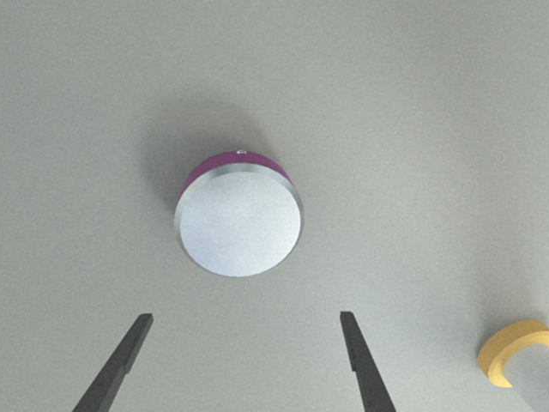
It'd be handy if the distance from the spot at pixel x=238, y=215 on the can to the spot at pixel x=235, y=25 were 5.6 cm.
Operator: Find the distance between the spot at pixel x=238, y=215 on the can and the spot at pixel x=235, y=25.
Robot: 11.2 cm.
